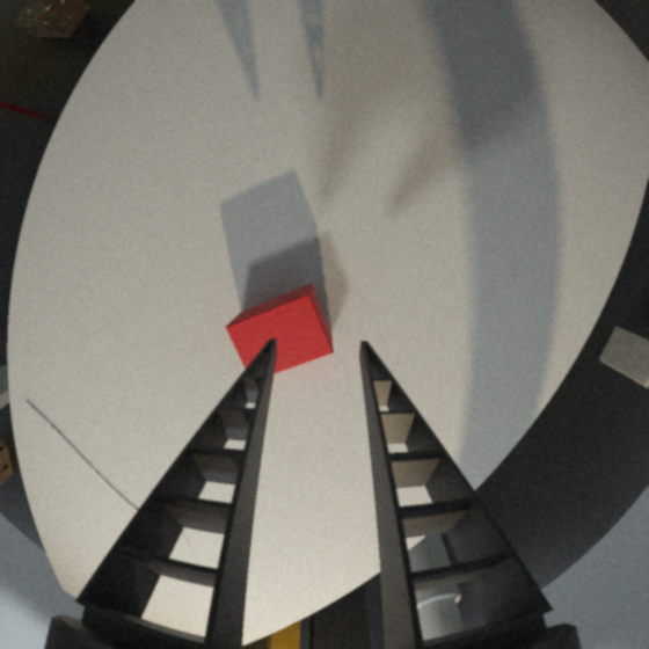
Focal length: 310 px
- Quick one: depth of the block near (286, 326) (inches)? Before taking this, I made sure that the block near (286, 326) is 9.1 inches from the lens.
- 9.1 inches
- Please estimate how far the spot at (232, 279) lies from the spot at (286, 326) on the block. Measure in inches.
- ~3.3 inches
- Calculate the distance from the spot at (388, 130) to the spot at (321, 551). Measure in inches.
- ~21.8 inches
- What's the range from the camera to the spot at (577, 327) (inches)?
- ~11.4 inches
